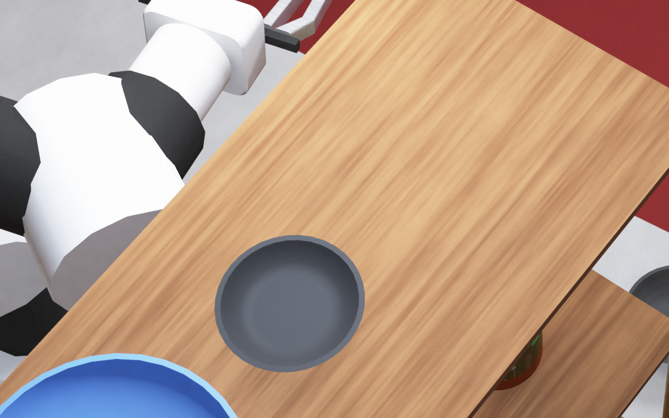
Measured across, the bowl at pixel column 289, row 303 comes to 0.075 m.
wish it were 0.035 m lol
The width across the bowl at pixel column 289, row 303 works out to 0.075 m.
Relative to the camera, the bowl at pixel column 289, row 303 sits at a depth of 0.868 m.
